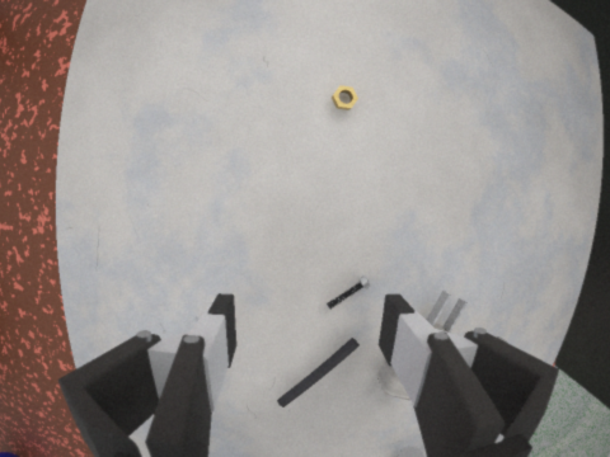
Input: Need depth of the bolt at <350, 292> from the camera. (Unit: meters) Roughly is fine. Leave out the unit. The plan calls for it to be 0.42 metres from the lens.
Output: 0.14
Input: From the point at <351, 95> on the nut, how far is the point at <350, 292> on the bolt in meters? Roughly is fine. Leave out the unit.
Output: 0.09
